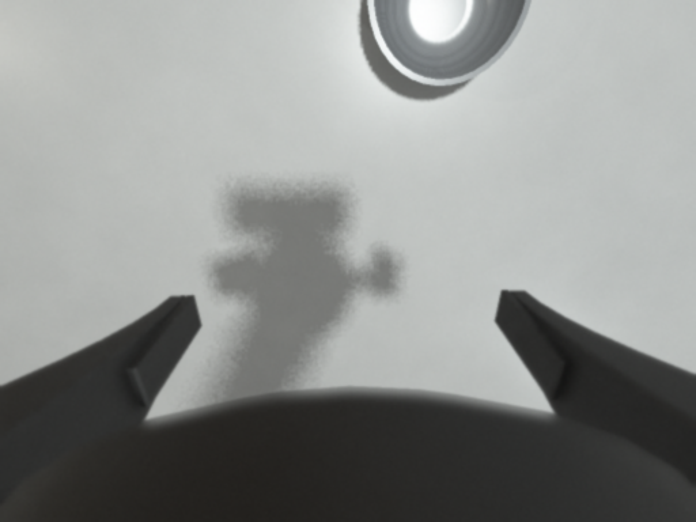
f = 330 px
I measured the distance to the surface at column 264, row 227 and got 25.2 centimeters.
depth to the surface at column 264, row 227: 25.2 centimeters
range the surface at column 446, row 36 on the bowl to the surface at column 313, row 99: 8.8 centimeters
